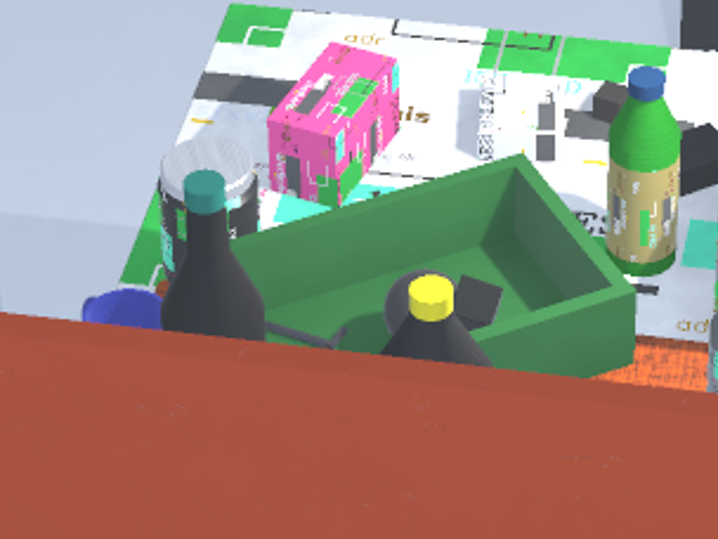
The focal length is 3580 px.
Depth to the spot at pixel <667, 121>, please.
~9.4ft
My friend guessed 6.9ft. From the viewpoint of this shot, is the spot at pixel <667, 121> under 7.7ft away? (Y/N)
N
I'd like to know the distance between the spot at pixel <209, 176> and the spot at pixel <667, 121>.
~1.5ft
